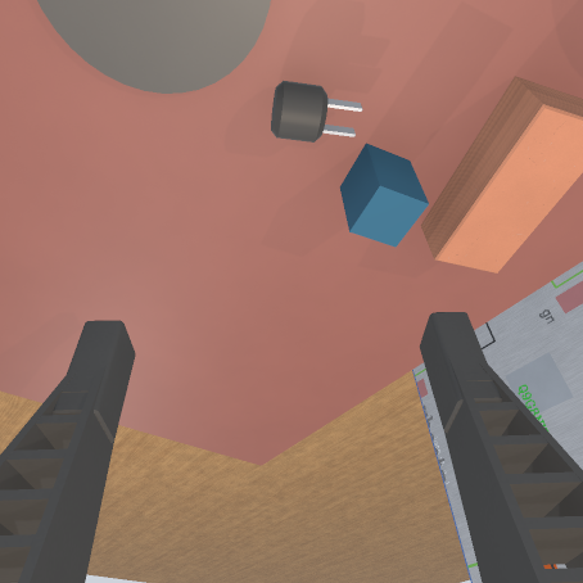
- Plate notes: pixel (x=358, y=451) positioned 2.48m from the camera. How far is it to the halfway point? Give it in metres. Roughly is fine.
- 1.24m
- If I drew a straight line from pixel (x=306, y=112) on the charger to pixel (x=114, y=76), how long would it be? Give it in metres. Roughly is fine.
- 0.09m
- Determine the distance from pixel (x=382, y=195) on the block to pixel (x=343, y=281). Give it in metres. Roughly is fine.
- 0.1m
